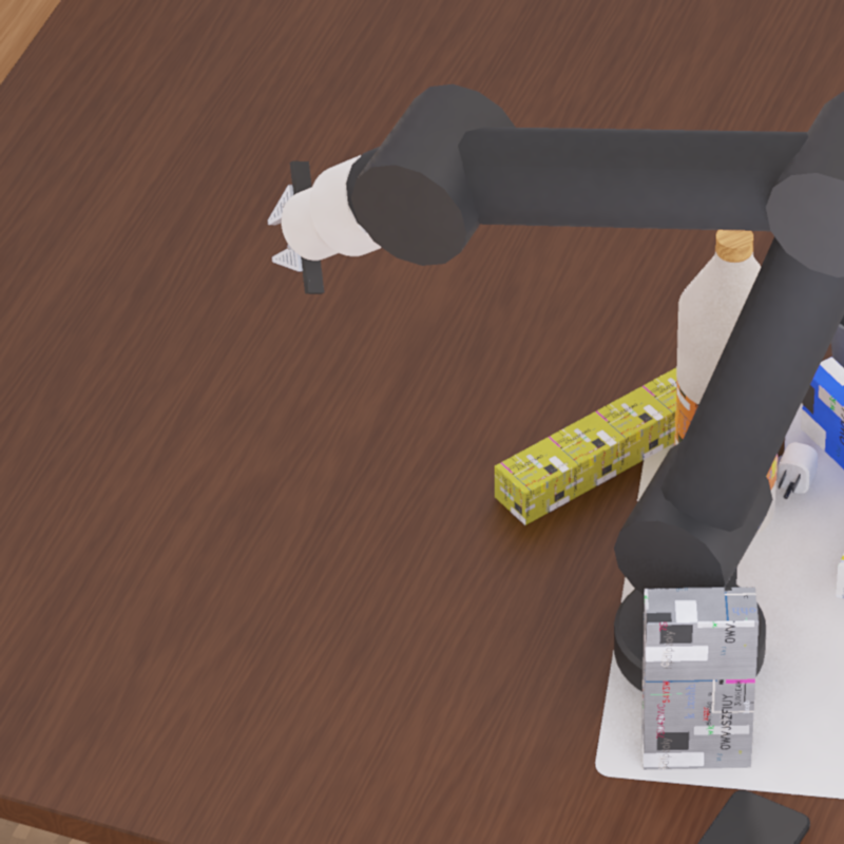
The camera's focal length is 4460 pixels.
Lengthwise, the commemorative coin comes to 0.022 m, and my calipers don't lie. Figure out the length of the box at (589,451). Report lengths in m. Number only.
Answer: 0.18
